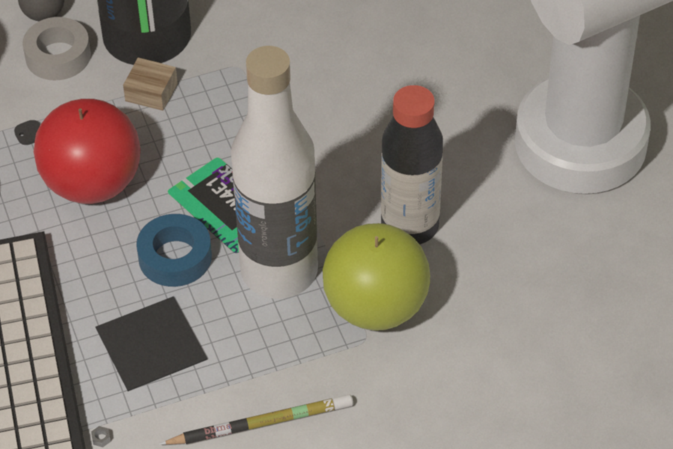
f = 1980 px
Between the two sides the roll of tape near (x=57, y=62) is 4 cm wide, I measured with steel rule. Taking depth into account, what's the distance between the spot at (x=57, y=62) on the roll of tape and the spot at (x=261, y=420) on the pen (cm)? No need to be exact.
29
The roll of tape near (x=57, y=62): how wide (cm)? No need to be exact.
4
